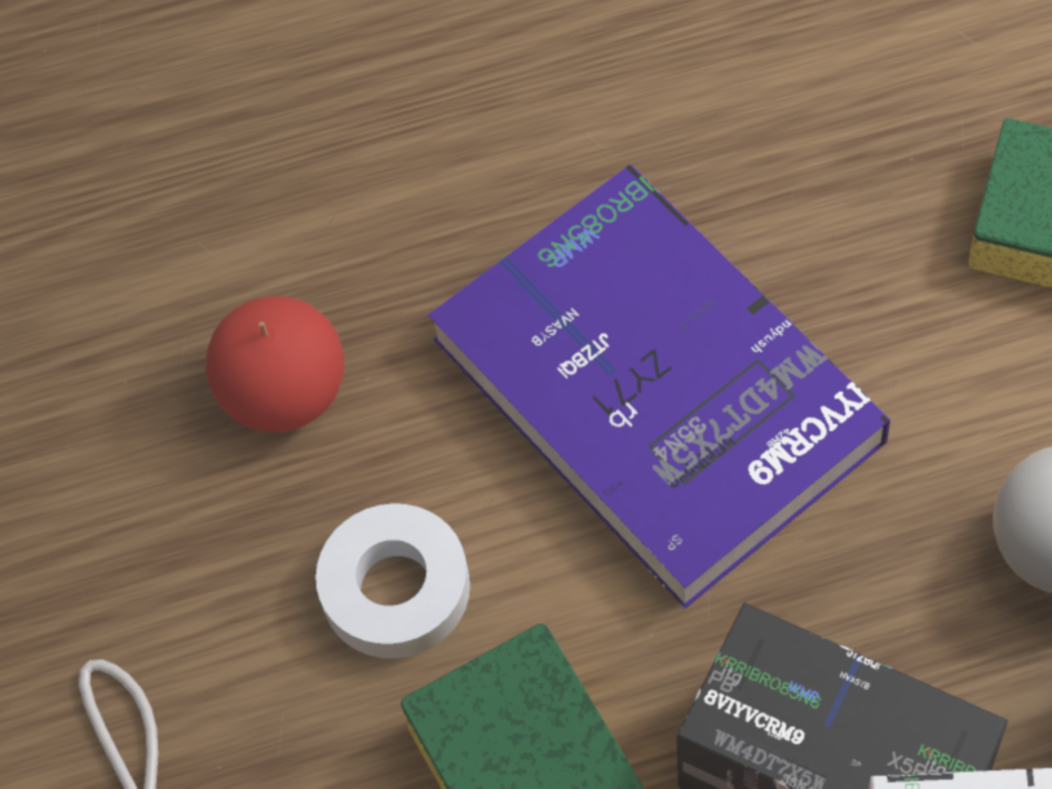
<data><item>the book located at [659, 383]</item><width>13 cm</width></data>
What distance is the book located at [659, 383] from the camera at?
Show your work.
Actual span ≈ 13.0 cm (from the question)
Endpoints: (558, 471), (754, 287)
Span in the image = √((754 − 558)² + (471 − 287)²) = 269 px
Focal length ≈ 2480 px
Distance from the camera = focal length × actual span / span in the image = 2480 × 13.0 / 269 = 119.9 cm
